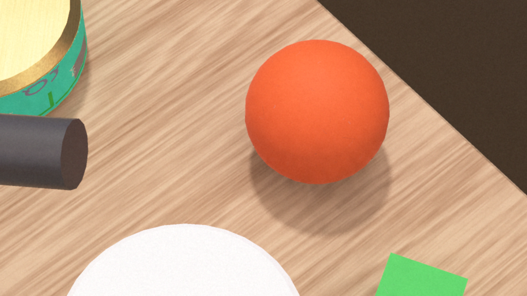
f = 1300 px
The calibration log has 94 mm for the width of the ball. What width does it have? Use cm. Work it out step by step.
Real span = 9.4 cm (your figure)
No estimate is needed, so the answer is 9.4 cm.
